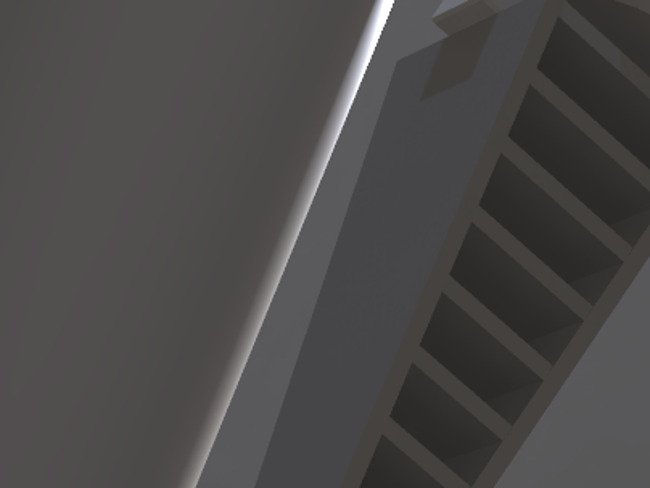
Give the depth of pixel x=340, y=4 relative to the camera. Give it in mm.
857 mm
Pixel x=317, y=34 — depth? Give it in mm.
857 mm
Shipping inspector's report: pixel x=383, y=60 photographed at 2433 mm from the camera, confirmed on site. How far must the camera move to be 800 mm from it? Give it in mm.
1633 mm
